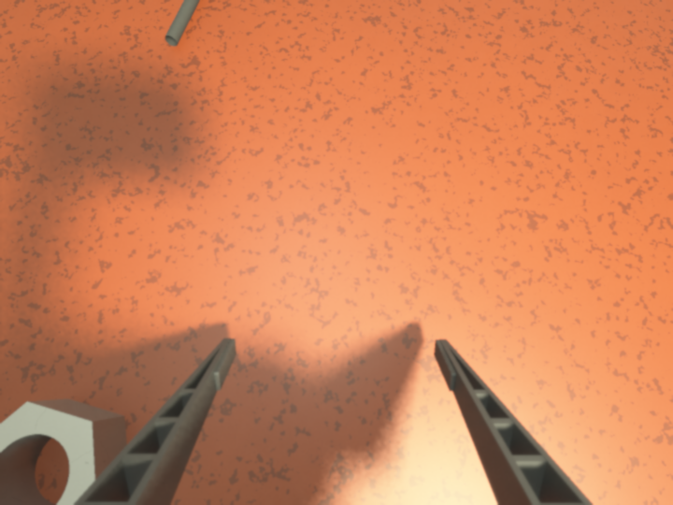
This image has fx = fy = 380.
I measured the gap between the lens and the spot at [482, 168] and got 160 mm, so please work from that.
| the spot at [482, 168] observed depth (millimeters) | 160 |
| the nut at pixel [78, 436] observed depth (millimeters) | 107 |
